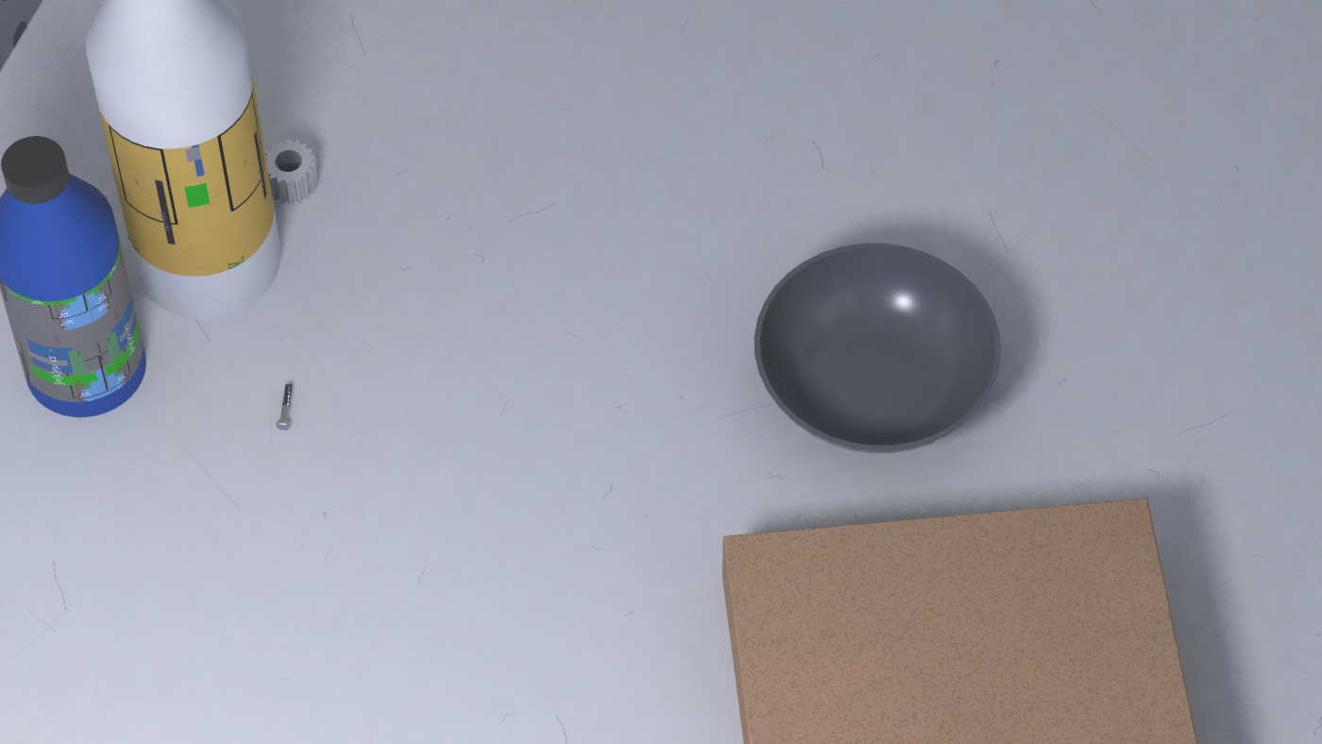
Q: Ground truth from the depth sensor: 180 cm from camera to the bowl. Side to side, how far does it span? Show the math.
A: Distance = 180.0 cm (given)
Edge pixels: (754, 348), (1000, 348)
Size in the image = 1000 - 754 = 246 px
Focal length ≈ 3550 px
Actual size = distance · size in the image / focal length = 180.0 · 246 / 3550 = 12.5 cm
